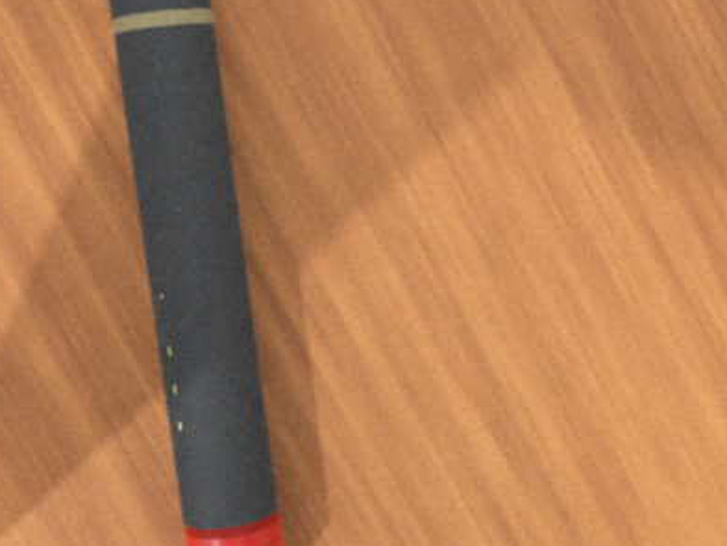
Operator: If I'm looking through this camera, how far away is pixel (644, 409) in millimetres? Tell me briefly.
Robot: Along the camera's viewing axis, pixel (644, 409) is 130mm out.
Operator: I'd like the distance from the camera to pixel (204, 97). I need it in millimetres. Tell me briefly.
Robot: Measured from the camera, pixel (204, 97) is 120mm away.
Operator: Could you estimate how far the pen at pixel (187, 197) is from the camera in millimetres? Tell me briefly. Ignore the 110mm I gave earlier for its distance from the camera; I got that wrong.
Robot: Along the camera's viewing axis, the pen at pixel (187, 197) is 120mm out.
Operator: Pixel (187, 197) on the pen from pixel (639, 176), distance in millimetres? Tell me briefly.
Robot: The segment joining pixel (187, 197) on the pen and pixel (639, 176) has a length of 44mm.
